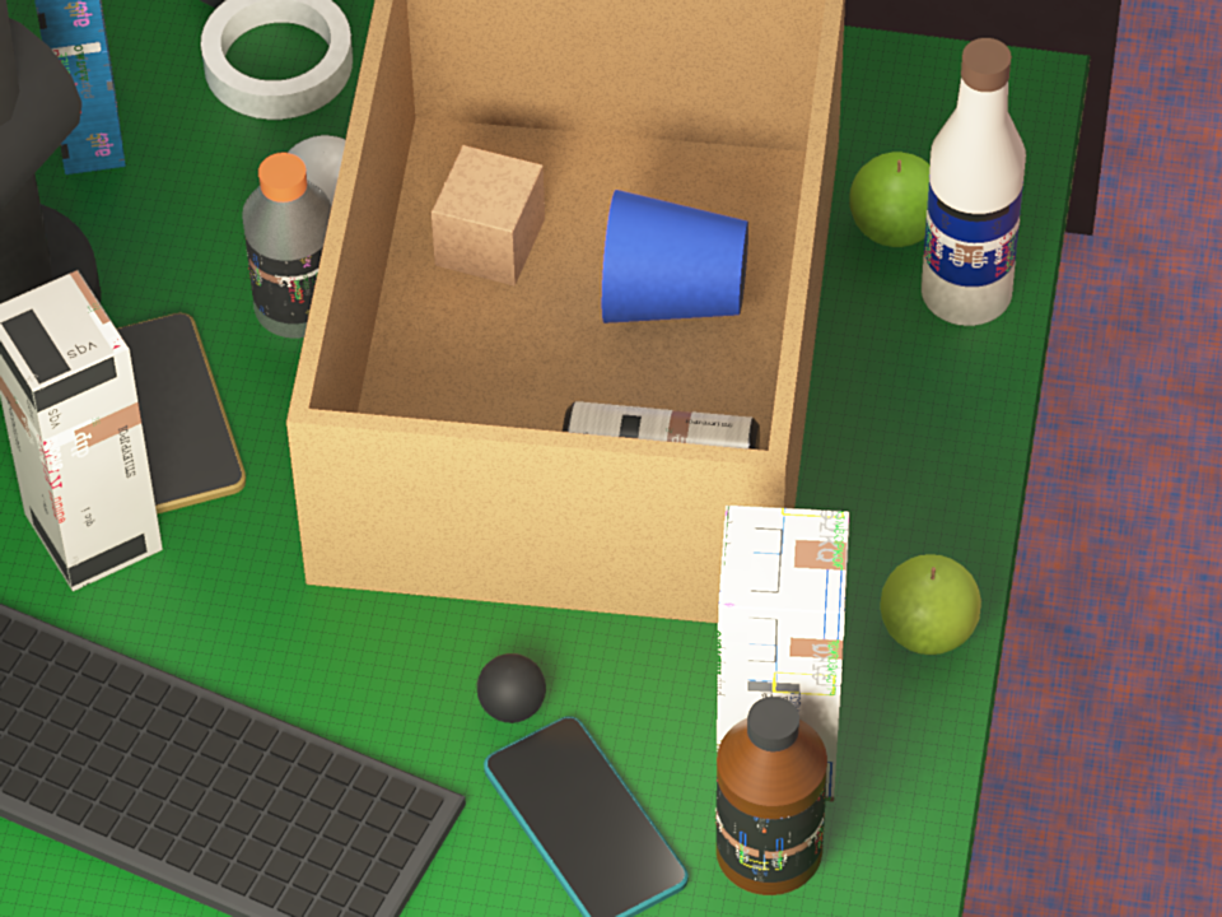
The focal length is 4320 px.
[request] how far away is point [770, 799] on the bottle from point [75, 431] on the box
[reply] 0.48 metres.
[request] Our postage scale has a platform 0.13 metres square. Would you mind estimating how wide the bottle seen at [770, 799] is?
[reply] 0.06 metres.
